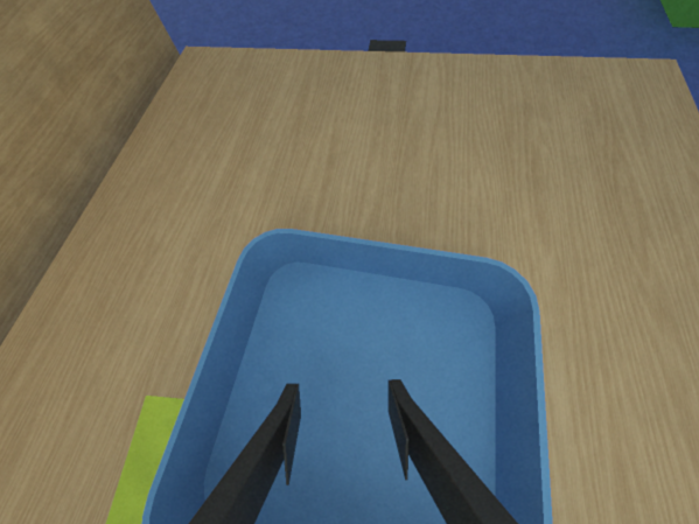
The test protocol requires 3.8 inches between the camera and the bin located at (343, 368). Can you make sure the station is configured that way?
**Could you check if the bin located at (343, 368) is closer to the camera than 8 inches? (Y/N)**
N.

